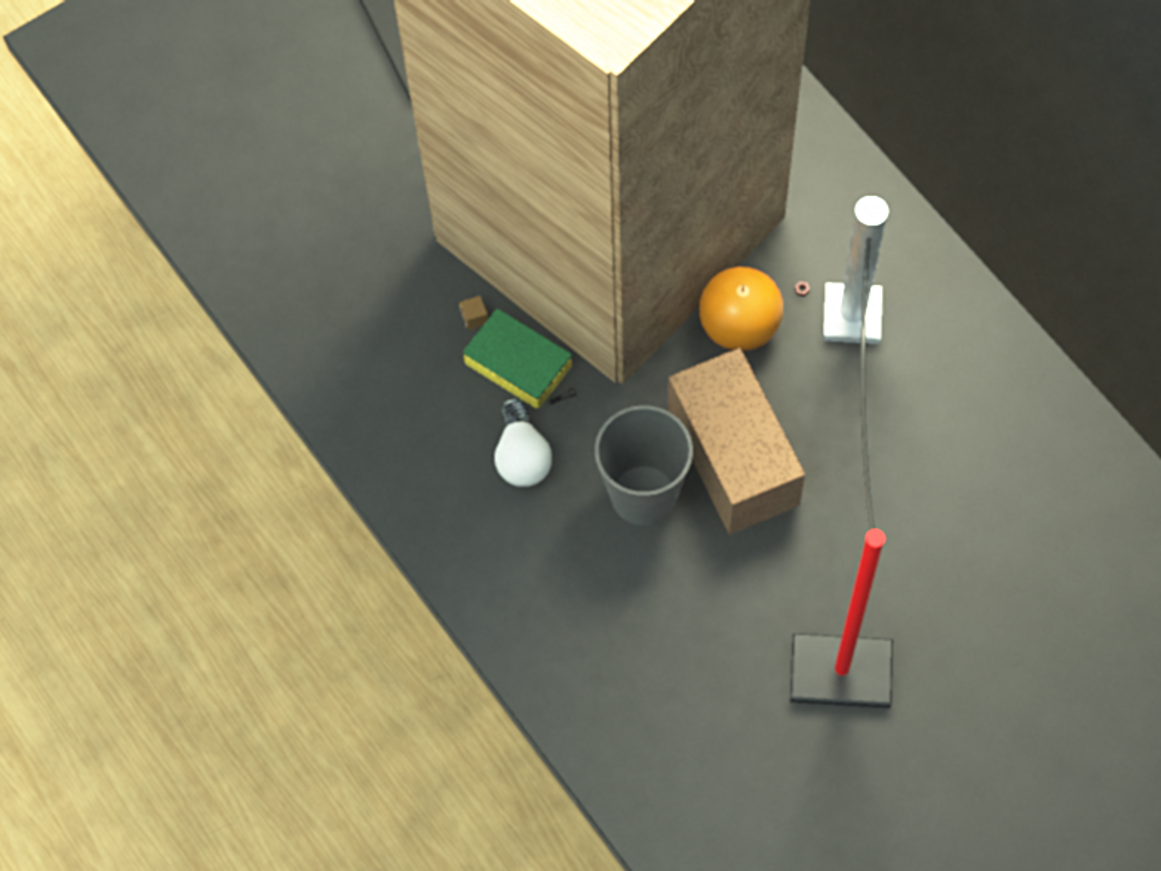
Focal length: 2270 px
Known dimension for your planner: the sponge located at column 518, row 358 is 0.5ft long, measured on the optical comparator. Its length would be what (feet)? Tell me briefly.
It's 0.5ft long.
